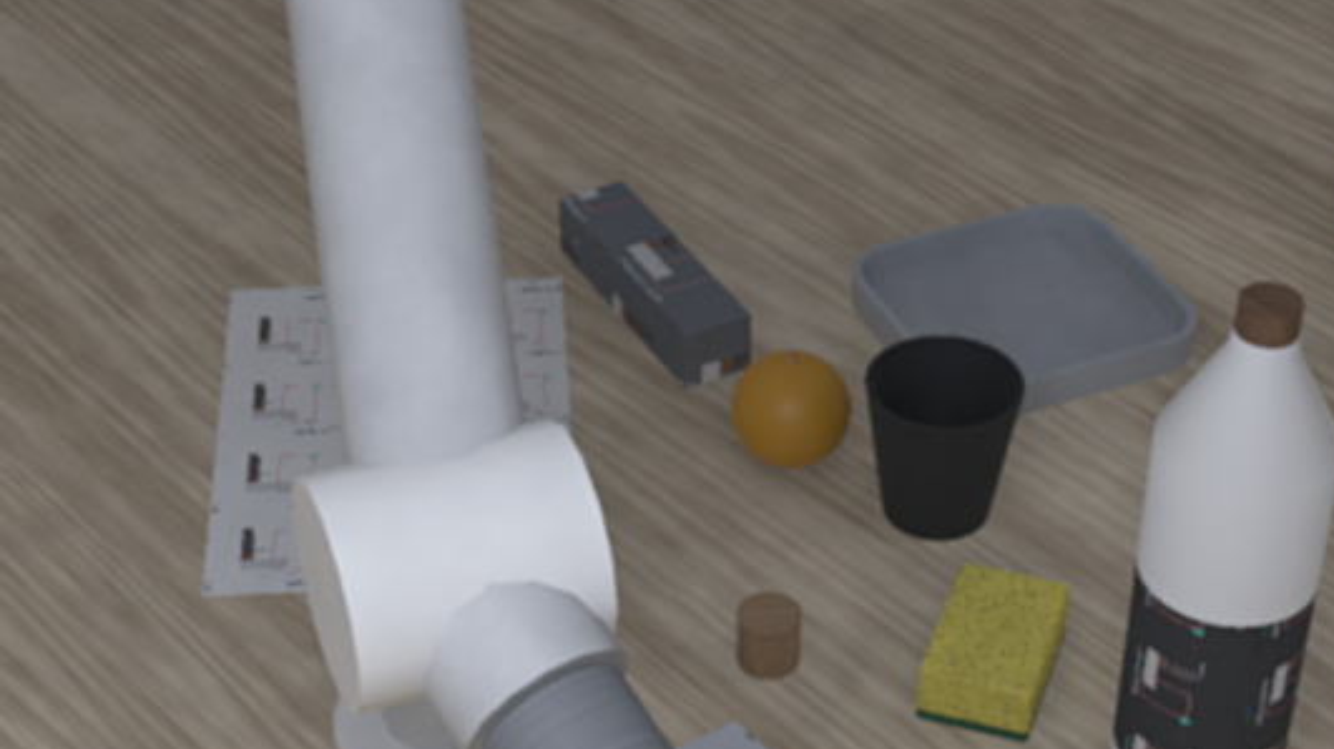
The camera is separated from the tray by 175 centimetres.
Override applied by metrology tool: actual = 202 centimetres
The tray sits 202 centimetres from the camera.
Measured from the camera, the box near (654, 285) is 194 centimetres away.
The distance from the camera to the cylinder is 167 centimetres.
